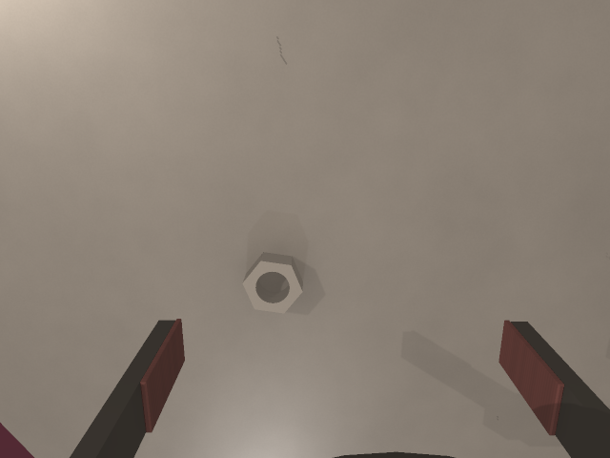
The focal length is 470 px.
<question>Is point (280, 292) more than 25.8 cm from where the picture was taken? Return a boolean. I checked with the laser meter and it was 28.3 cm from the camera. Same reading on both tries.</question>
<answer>true</answer>
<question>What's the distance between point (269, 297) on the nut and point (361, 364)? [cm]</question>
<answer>about 7.7 cm</answer>
